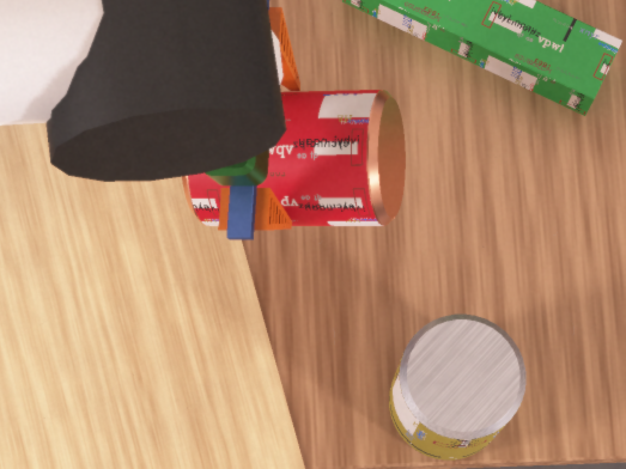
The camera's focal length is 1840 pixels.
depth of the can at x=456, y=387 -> 106.8 cm
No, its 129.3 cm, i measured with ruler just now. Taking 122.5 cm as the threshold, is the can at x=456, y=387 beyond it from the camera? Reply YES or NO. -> YES
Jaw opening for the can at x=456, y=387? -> 8.7 cm
